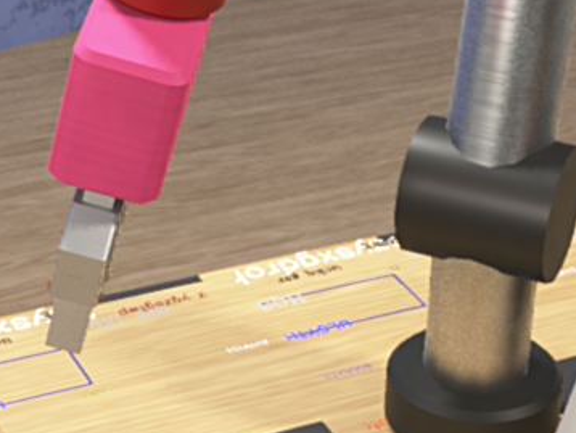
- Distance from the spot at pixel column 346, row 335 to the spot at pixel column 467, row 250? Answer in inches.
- 7 inches.
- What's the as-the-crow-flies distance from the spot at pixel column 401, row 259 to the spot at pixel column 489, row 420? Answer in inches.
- 9 inches.
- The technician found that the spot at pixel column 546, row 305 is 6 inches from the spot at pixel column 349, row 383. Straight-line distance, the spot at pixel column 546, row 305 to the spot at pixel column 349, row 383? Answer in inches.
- 6 inches.
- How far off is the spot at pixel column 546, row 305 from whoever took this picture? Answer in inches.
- 47 inches.
